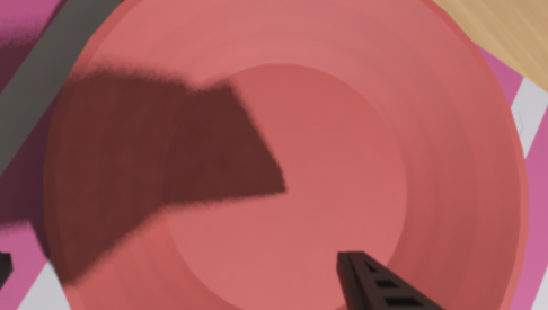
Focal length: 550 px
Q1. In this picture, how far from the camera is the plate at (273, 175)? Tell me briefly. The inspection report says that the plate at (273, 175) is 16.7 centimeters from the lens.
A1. 16.7 centimeters.

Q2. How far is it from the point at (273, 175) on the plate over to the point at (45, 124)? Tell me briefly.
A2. 6.8 centimeters

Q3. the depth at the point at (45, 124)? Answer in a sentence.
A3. That's 15.3 centimeters.

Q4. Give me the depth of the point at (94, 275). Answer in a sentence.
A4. That's 13.4 centimeters.

